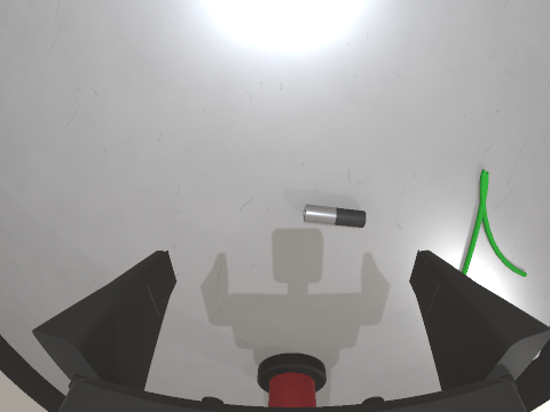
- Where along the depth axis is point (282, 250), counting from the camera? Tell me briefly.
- About 25.8 centimeters from the camera.
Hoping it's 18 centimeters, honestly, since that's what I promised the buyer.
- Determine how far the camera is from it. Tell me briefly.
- Somewhere near 25.8 centimeters.
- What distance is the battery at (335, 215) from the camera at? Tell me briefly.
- Looks like 22.6 centimeters.
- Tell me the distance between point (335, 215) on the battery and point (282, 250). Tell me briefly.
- Just about 6.1 centimeters.
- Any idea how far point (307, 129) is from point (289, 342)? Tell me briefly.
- Close to 24.1 centimeters.
